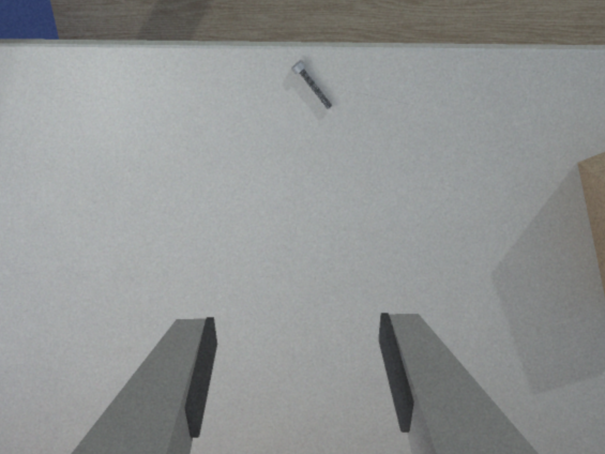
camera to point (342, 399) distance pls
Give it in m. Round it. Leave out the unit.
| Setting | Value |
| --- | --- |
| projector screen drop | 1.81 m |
0.57
